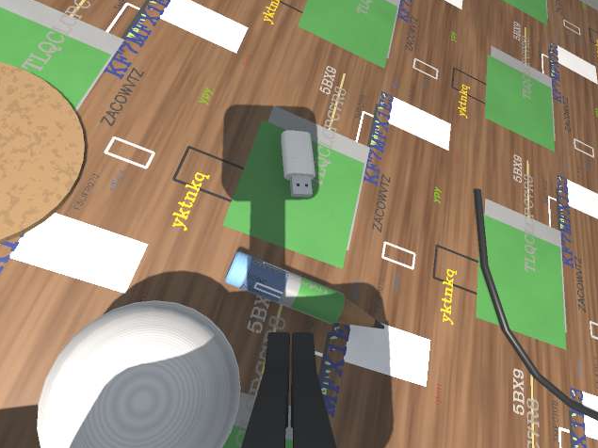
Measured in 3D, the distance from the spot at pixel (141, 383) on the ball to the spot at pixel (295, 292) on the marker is 8.9 centimetres.
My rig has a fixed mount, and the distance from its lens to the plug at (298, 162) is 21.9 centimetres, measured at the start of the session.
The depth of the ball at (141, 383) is 10.8 centimetres.
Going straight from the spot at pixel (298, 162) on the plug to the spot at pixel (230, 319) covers 9.7 centimetres.
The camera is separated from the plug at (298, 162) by 21.9 centimetres.
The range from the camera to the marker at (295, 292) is 18.4 centimetres.
